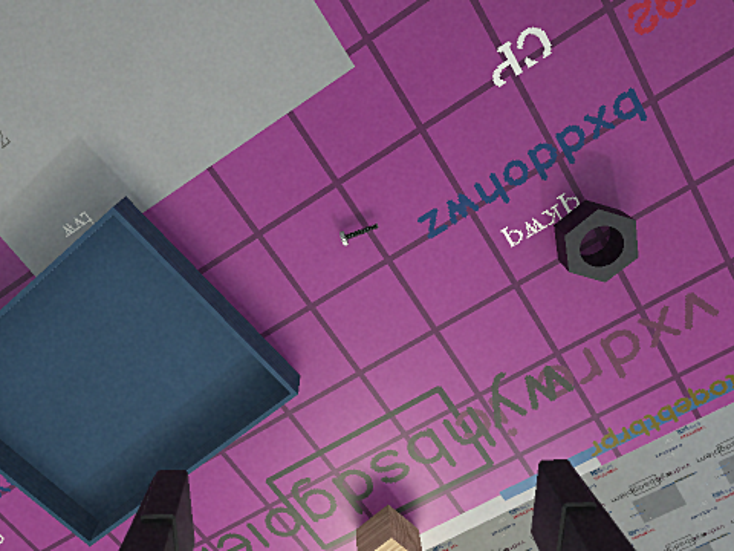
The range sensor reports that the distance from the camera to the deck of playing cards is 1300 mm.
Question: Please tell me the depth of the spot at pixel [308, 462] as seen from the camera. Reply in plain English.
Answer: Close to 368 mm.

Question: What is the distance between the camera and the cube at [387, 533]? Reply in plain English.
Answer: Somewhere near 362 mm.

